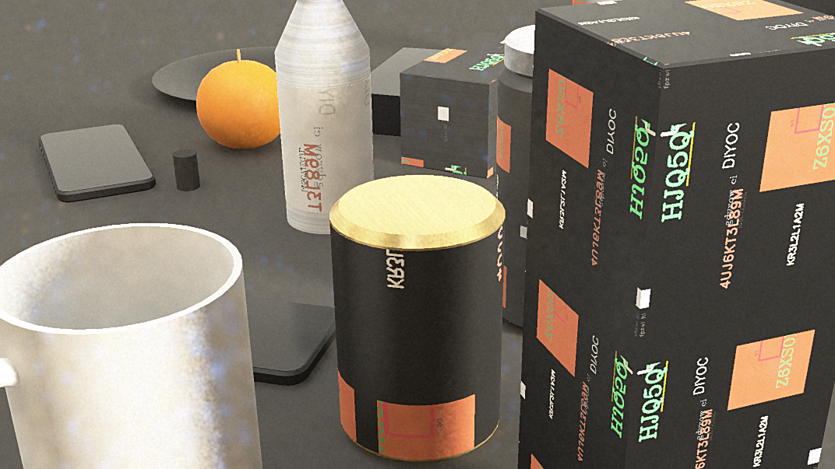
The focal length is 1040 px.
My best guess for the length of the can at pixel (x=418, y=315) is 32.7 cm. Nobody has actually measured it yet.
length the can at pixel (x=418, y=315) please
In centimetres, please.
12.6 cm
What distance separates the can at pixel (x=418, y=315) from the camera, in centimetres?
42.1 cm
